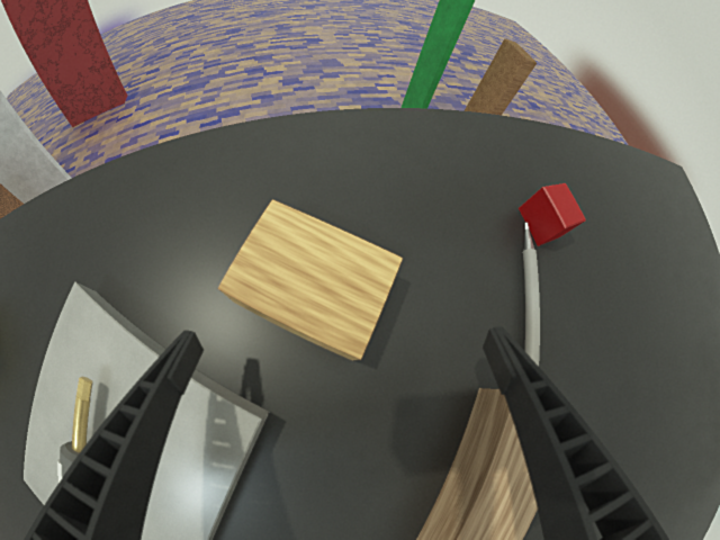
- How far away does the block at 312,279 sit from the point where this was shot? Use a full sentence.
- In camera coordinates, the block at 312,279 has a depth of 12.4 centimeters.
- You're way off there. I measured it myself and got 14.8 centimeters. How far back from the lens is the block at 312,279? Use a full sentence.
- The z-distance from the camera to the block at 312,279 is 14.8 centimeters.
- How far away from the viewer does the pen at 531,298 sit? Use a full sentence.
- The pen at 531,298 is at a depth of 19.4 centimeters.
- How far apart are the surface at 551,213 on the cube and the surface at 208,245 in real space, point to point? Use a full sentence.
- A straight line from the surface at 551,213 on the cube to the surface at 208,245 would be 26.9 centimeters long.
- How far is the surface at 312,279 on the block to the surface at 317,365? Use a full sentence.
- The straight-line distance between the surface at 312,279 on the block and the surface at 317,365 is 5.6 centimeters.
